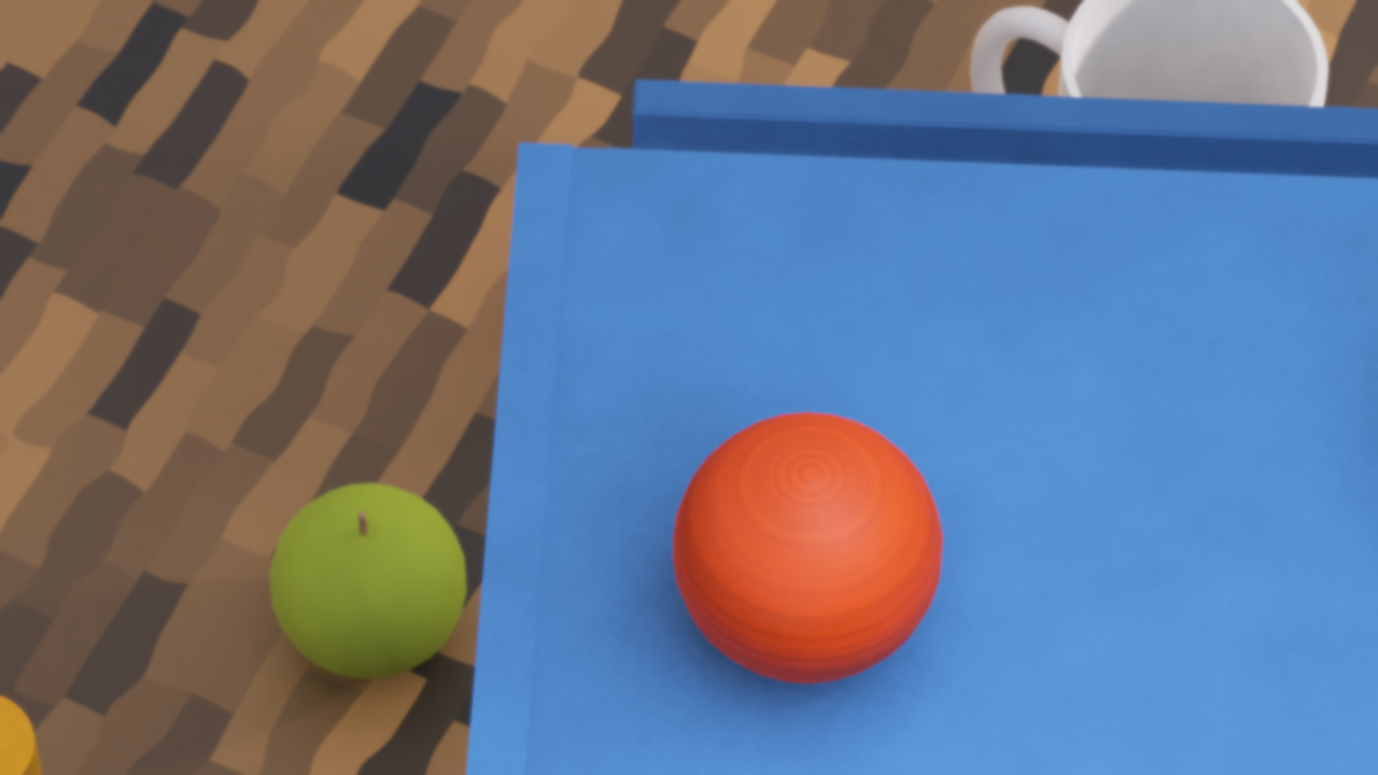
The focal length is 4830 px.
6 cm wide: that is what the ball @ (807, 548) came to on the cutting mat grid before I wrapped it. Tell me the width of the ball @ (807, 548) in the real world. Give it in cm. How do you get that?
Real size ~ 6.0 cm (given)
Answer: 6.0 cm
